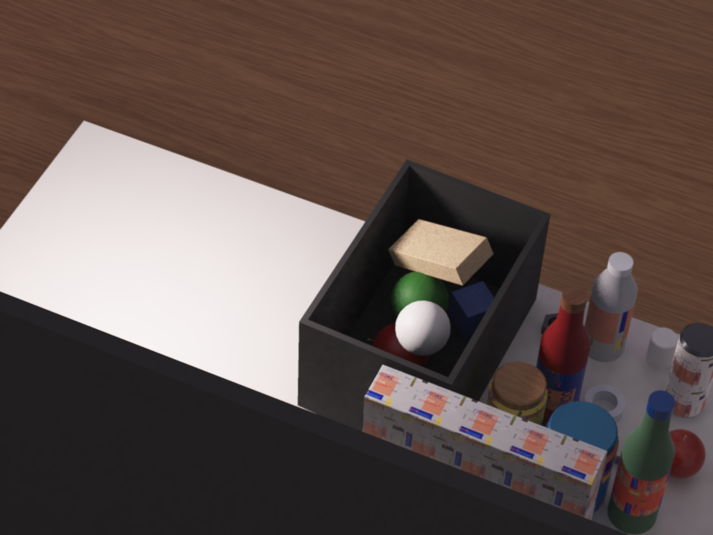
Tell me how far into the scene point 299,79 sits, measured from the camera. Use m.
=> Maybe 4.11 m.
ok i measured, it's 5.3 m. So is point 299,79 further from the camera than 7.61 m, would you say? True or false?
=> false
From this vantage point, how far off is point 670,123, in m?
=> 5.24 m from the camera.
